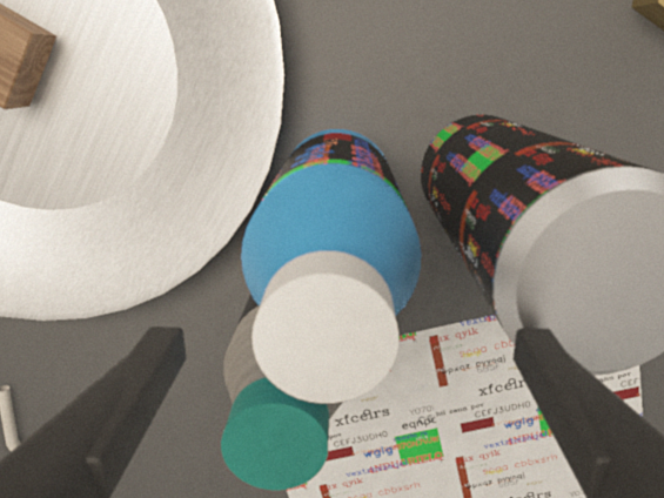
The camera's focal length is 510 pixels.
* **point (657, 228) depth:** 10.8 cm
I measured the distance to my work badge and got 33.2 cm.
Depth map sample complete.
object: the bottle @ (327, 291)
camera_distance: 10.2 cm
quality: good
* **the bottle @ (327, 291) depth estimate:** 10.2 cm
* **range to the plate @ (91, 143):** 23.7 cm
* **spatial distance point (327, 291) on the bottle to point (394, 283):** 2.9 cm
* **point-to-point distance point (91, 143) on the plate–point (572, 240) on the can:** 21.1 cm
